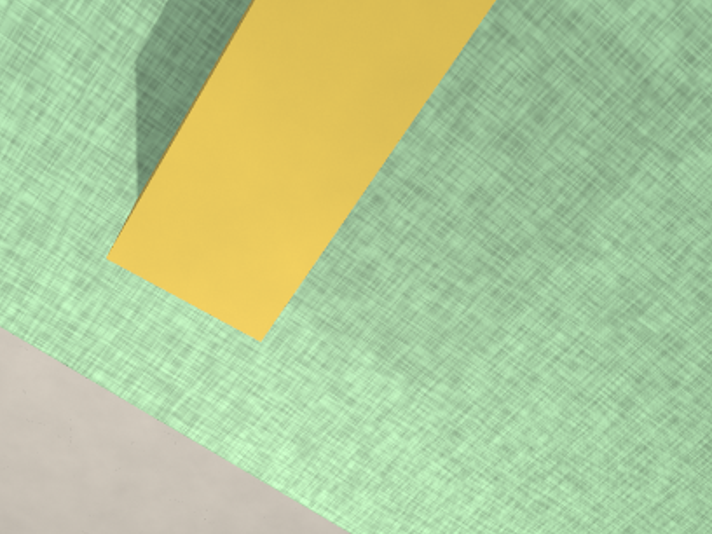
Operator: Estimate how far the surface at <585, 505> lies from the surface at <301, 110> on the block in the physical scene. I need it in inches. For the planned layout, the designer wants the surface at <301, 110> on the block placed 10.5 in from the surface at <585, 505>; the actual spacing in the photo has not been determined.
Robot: 9.8
